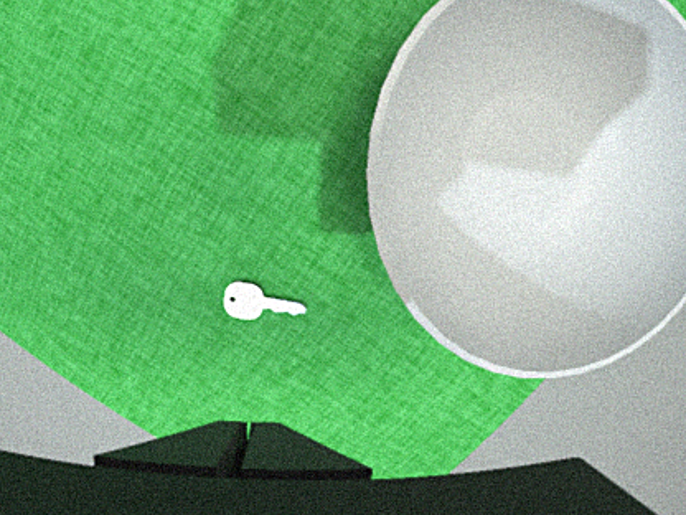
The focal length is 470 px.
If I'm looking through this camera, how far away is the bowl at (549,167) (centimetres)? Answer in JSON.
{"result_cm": 20.7}
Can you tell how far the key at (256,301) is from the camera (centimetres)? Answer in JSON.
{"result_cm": 22.5}
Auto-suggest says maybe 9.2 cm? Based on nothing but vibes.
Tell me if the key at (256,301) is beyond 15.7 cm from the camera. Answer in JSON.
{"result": true}
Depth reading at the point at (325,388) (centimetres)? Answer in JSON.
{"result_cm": 24.7}
